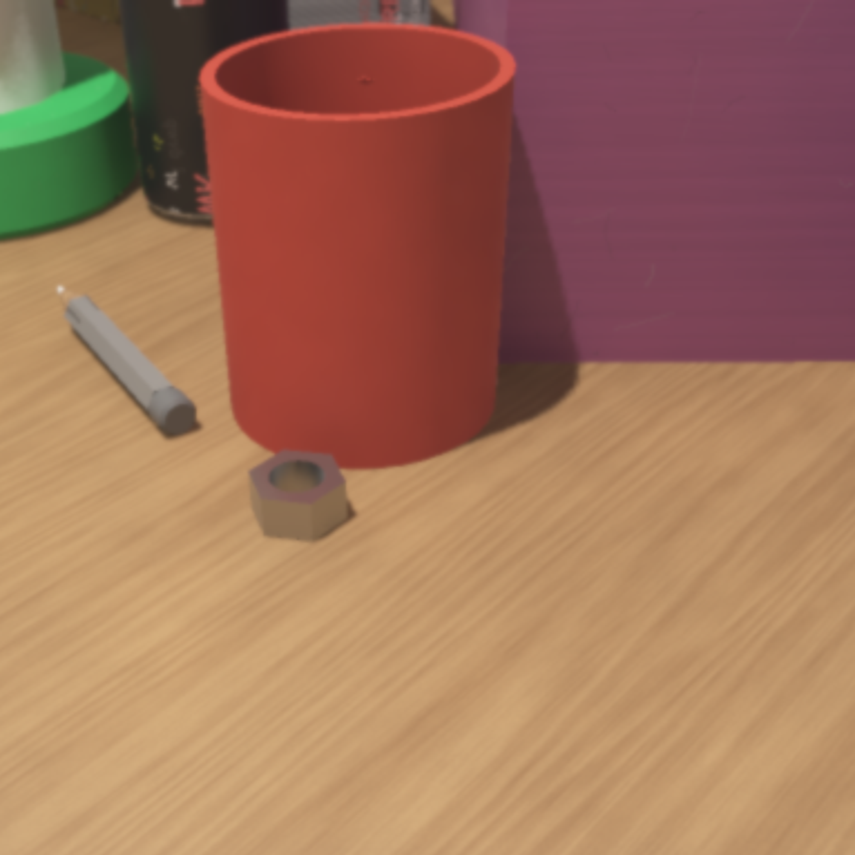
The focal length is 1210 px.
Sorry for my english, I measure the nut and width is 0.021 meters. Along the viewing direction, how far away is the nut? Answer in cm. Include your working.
Actual span: about 2.1 cm (as stated)
Edges: (250, 499), (345, 493)
Span in the image = sqrt((345 - 250)^2 + (499 - 493)^2) = 95 px
Distance from the camera = focal length * actual span / span in the image = 1210 * 2.1 / 95 = 26.7 cm
